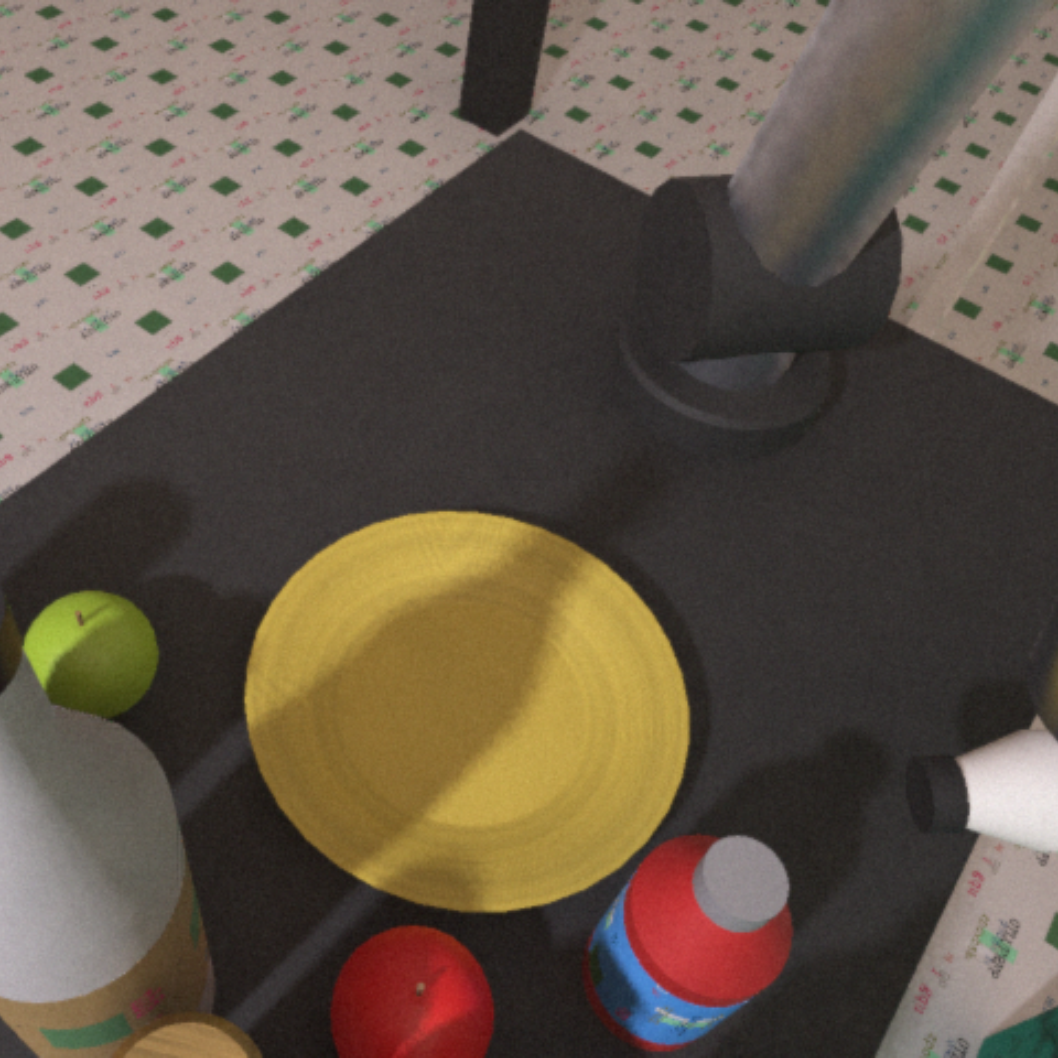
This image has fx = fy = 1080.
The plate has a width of 21 cm.
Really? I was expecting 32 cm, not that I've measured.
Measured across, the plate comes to 21 cm.
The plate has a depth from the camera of 55 cm.
